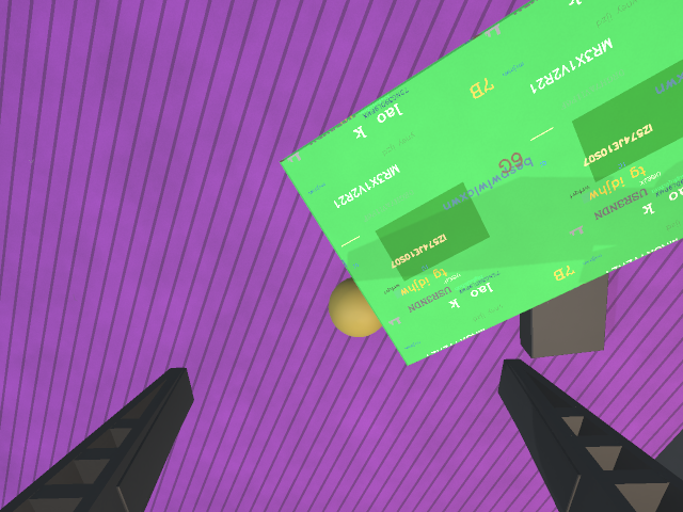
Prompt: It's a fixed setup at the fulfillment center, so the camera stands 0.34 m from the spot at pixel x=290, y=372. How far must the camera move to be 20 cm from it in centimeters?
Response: 14 cm

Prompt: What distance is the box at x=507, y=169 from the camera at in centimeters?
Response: 17.5 cm

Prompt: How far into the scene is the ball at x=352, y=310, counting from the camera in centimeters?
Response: 26.5 cm

